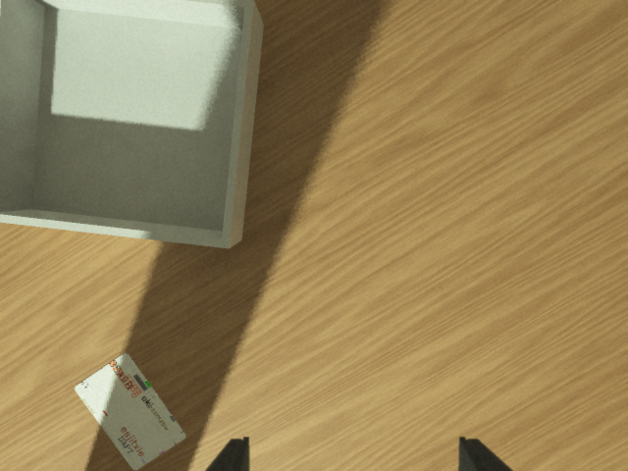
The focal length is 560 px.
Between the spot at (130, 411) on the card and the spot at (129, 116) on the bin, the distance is 9 in.
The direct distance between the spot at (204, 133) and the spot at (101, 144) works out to 3 in.
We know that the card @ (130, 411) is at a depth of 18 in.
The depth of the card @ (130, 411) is 18 in.
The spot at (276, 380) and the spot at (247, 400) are 1 in apart.
